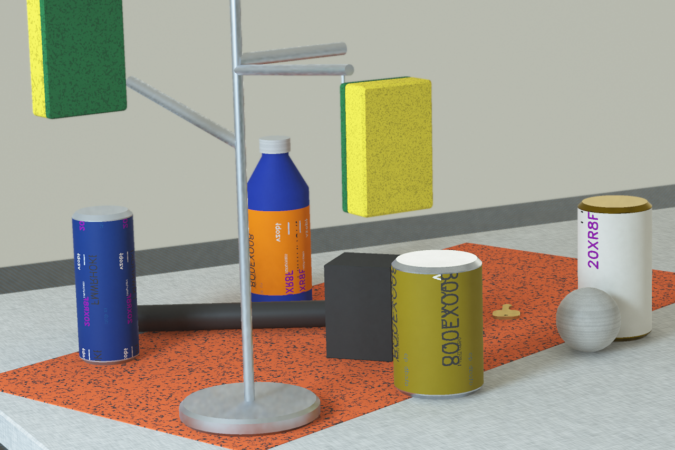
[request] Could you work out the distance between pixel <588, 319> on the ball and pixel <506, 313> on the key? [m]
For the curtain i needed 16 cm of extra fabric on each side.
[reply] 0.17 metres
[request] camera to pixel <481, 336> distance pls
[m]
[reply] 1.67 metres
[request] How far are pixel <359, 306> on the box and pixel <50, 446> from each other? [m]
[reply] 0.33 metres
